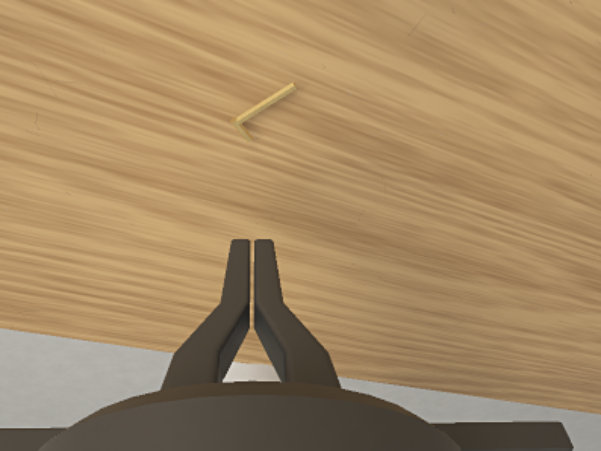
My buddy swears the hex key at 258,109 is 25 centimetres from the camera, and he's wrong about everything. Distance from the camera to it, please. Roughly 20.9 centimetres.
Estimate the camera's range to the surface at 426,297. Roughly 34.4 centimetres.
